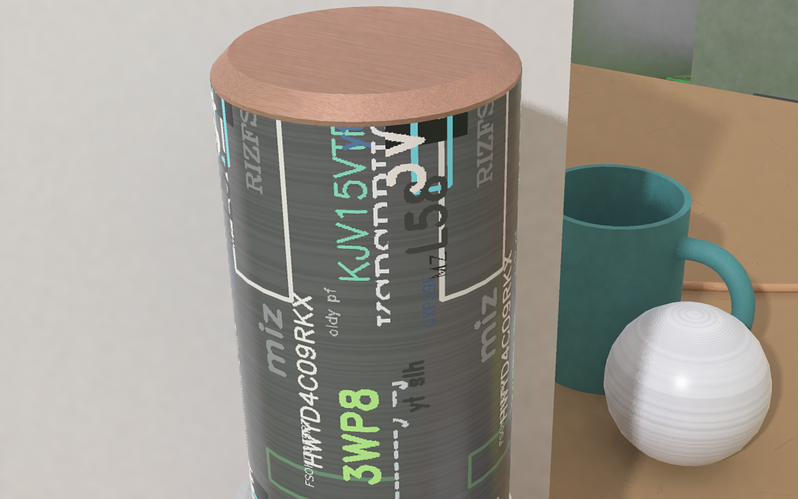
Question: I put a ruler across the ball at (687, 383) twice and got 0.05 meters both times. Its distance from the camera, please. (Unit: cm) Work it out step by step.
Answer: True span = 5.0 cm (your figure)
Edge pixels: (628, 324), (746, 442)
Span in pixels = sqrt((746 - 628)^2 + (442 - 324)^2) = 167 px
Focal length ≈ 1180 px
Distance = focal length * true span / span in pixels = 1180 * 5.0 / 167 = 35.3 cm
